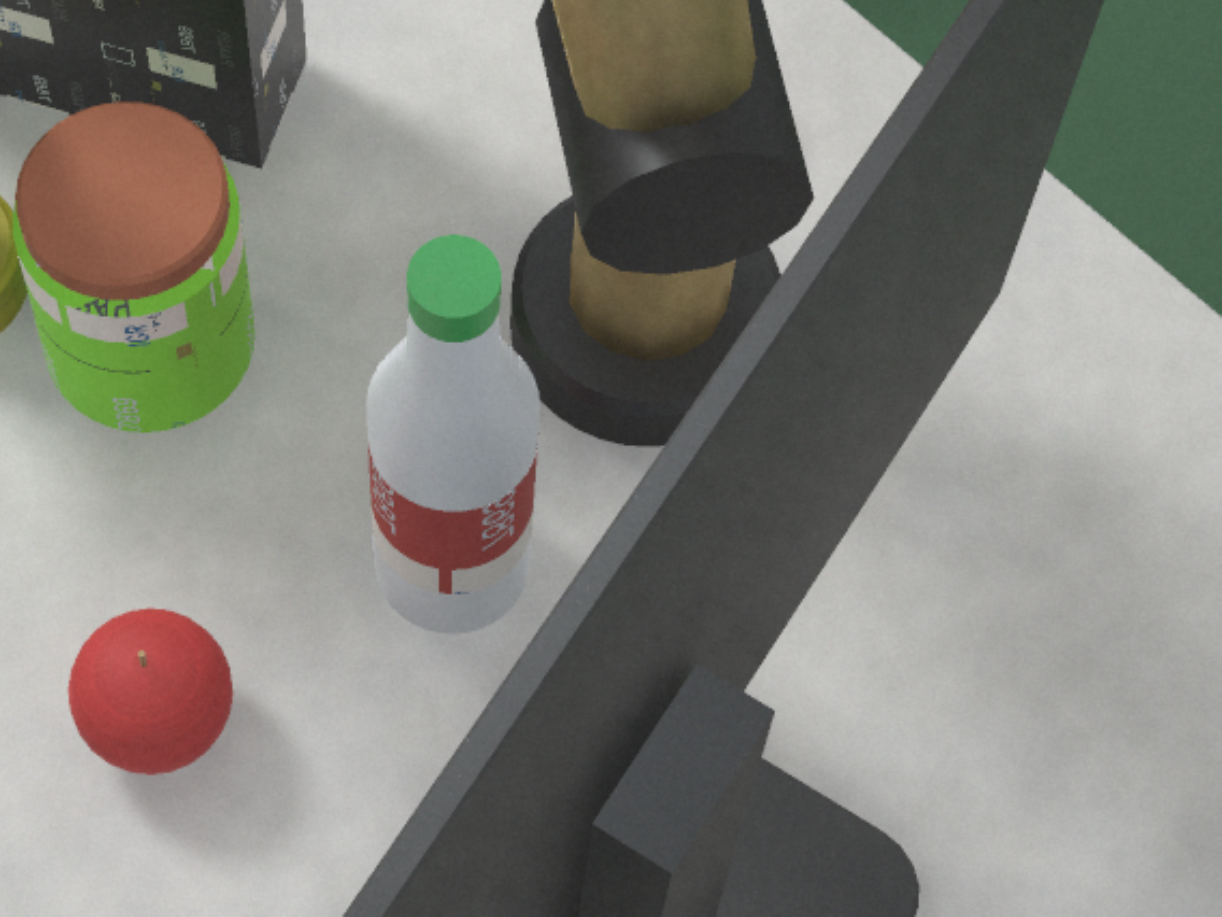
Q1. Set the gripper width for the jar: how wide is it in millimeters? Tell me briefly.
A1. Approximately 82 millimetres.

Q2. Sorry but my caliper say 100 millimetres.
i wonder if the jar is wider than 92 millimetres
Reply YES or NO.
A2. YES

